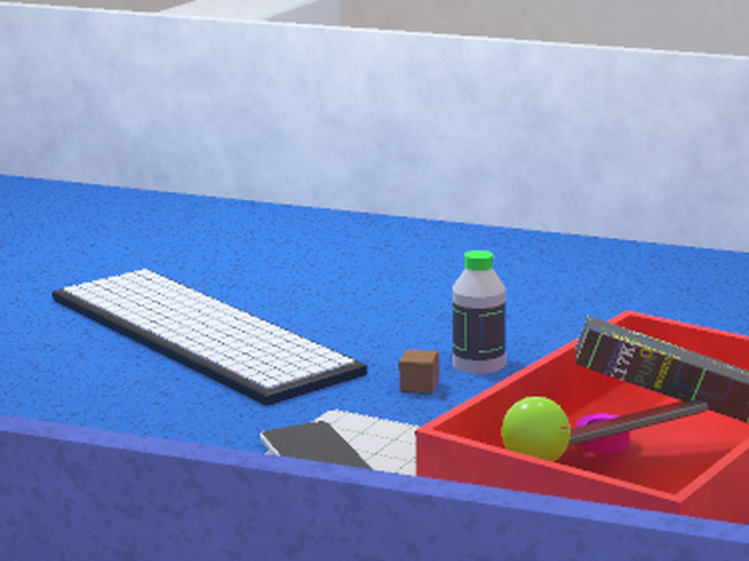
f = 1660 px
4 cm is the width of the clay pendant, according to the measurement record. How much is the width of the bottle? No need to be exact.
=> 6 cm or so.
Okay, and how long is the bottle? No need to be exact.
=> That's around 13 cm.
